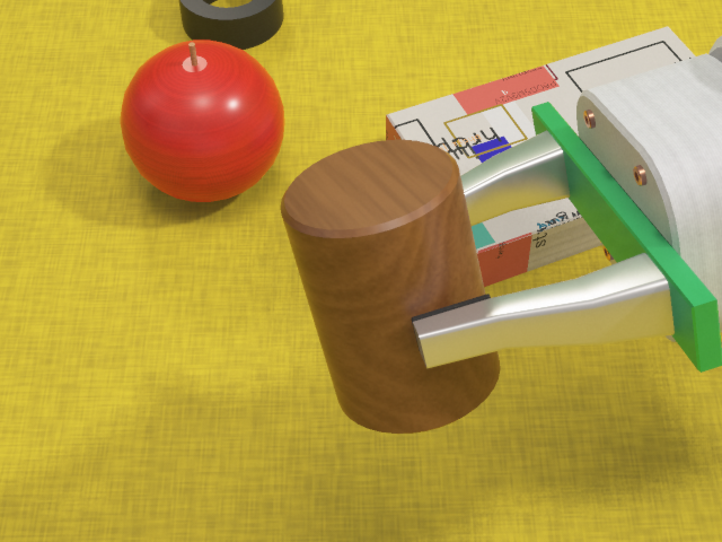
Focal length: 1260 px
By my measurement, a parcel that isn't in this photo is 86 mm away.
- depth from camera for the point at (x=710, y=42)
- In camera coordinates, the point at (x=710, y=42) has a depth of 605 mm.
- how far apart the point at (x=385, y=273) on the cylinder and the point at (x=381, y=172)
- The straight-line distance between the point at (x=385, y=273) on the cylinder and the point at (x=381, y=172) is 29 mm.
